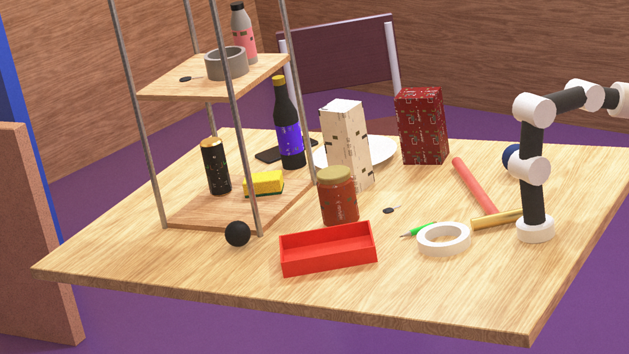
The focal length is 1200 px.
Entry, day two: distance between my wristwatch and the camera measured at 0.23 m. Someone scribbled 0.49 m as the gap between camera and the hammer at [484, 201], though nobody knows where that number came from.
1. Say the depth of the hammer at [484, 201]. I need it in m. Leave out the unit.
2.54
